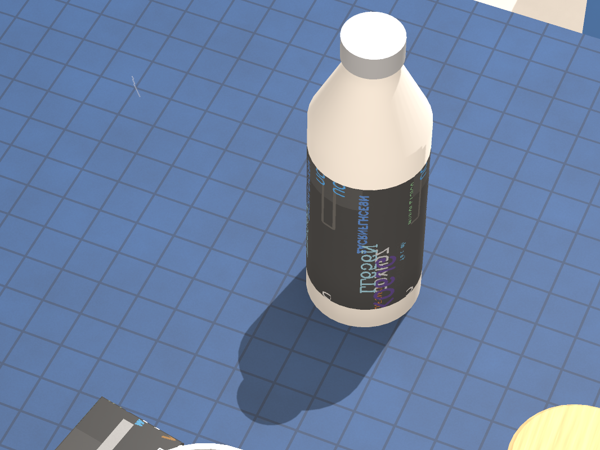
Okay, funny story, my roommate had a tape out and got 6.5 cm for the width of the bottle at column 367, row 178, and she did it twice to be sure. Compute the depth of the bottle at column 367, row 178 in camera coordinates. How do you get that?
Real size: about 6.5 cm, as given
Endpoints: (306, 168), (429, 170)
Apparent size = sqrt((429 - 306)^2 + (170 - 168)^2) = 123 px
Focal length: about 2150 px
Distance = focal length * real size / apparent size = 2150 * 6.5 / 123 = 113.6 cm
